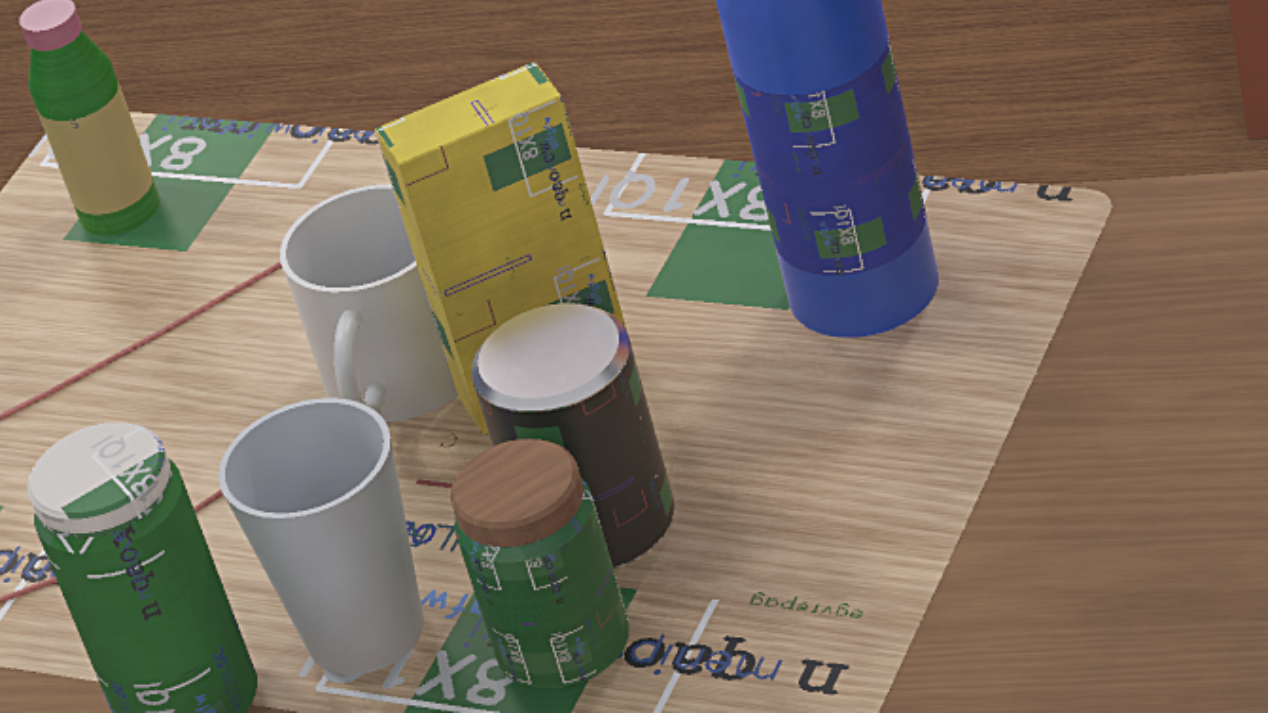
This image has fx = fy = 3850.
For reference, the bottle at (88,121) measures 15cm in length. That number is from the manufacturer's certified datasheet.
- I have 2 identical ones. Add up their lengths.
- 30cm
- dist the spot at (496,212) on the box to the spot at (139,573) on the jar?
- 28cm
